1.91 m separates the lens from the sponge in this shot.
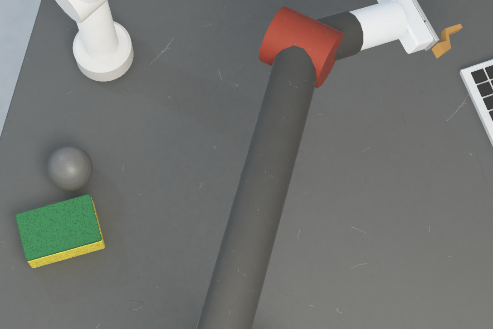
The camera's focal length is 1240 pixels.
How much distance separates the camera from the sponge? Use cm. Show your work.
Distance from the camera ≈ 191.0 cm (from the question)
There's nothing to calculate: the depth is 191.0 cm.
